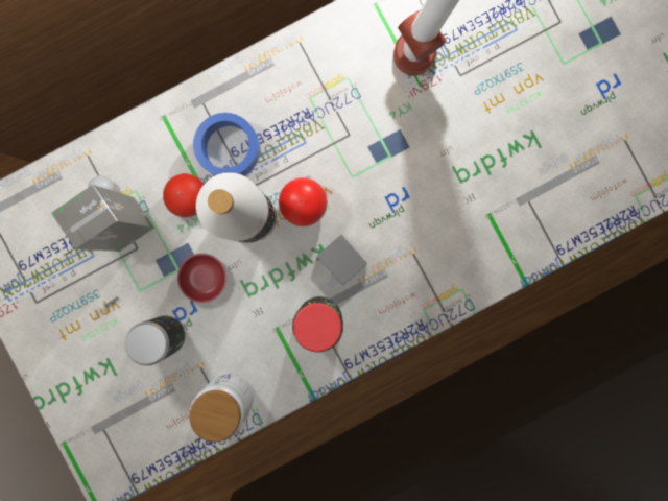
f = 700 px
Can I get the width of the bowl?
78 mm

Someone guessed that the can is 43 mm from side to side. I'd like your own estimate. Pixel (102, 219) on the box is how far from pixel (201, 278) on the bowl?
235 mm

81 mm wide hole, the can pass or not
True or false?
true

